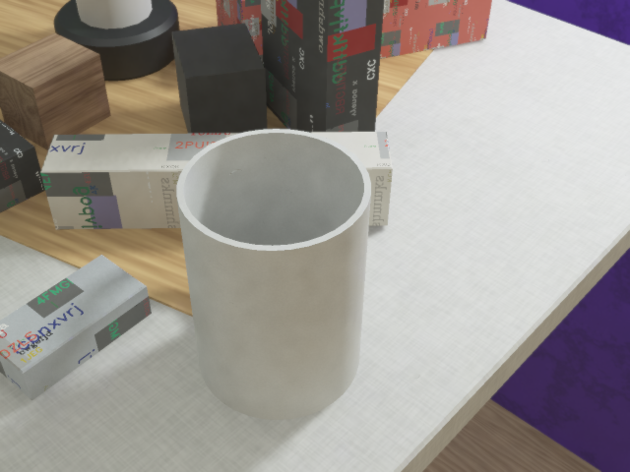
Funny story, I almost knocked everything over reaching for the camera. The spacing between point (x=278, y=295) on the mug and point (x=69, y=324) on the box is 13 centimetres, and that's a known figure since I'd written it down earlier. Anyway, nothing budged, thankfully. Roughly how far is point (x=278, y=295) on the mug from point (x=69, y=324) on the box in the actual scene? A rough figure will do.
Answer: 13 centimetres
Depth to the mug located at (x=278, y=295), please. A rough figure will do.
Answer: 34 centimetres
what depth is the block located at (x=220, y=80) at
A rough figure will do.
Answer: 52 centimetres
